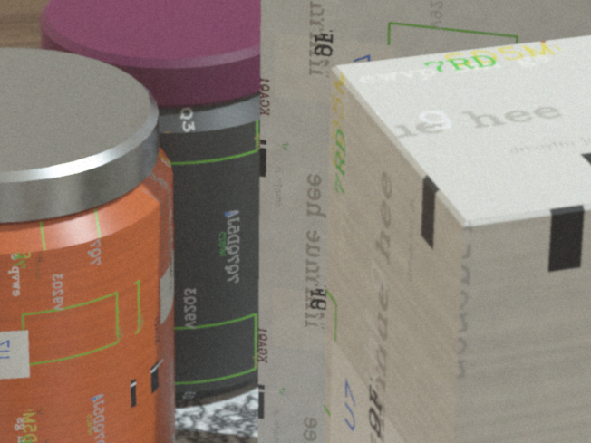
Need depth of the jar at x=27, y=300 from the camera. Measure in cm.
71 cm
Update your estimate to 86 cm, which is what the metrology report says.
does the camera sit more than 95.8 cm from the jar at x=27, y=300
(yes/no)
no
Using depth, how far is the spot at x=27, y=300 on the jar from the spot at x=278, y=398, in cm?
9.8 cm
